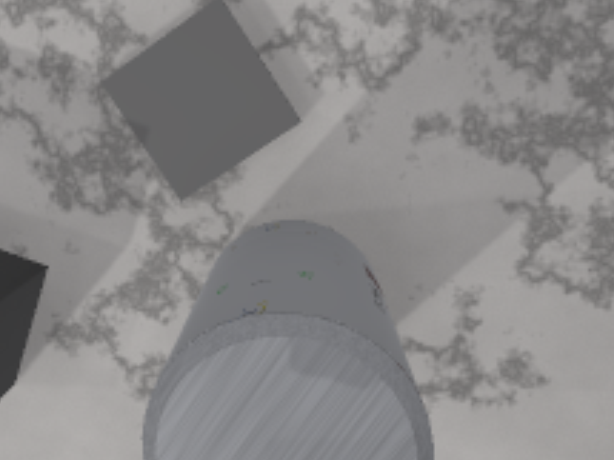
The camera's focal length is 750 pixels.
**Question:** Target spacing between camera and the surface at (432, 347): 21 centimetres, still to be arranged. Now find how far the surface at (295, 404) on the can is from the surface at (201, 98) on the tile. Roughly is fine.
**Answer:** roughly 13 centimetres

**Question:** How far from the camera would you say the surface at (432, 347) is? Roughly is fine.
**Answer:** roughly 29 centimetres

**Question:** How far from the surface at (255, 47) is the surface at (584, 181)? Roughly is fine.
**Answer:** roughly 12 centimetres

